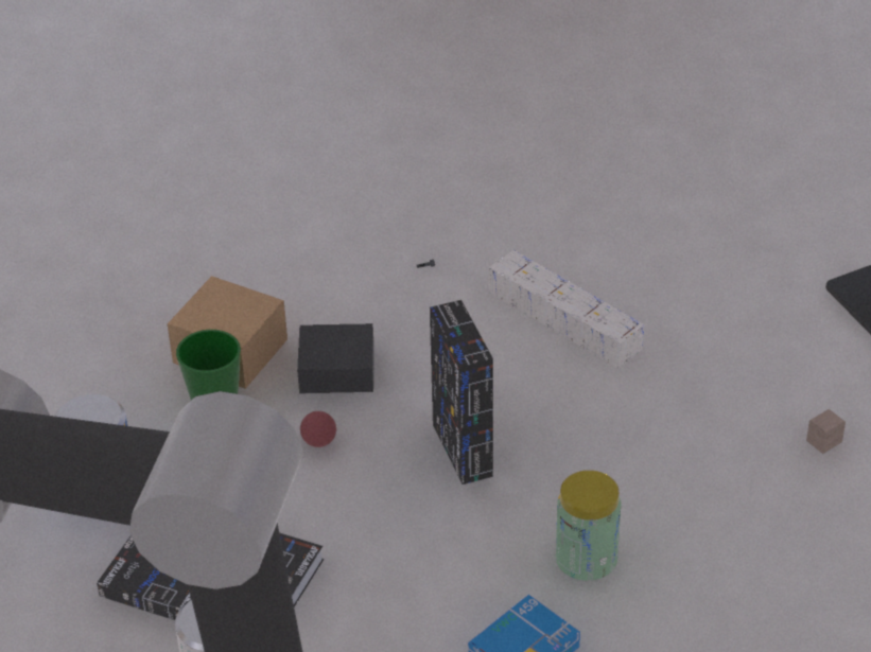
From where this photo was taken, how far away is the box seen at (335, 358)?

~7.4 ft

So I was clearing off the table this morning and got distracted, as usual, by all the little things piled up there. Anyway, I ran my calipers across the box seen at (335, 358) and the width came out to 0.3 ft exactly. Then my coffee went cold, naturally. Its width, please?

0.3 ft

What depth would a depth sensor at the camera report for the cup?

~8.1 ft

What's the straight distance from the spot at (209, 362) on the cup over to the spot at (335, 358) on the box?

~0.5 ft

